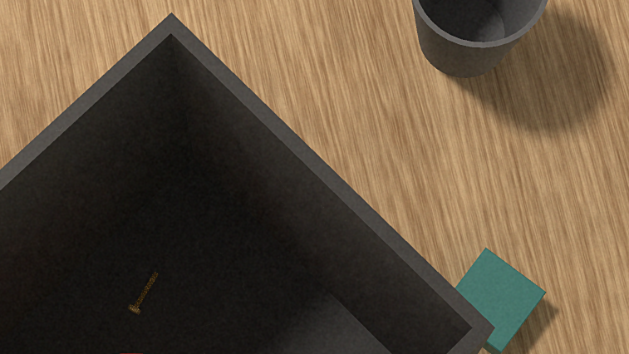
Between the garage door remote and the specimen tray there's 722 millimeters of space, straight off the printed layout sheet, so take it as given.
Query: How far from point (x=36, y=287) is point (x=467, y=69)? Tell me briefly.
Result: 265 millimeters or so.
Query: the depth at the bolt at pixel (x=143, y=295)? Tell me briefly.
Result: Somewhere near 993 millimeters.
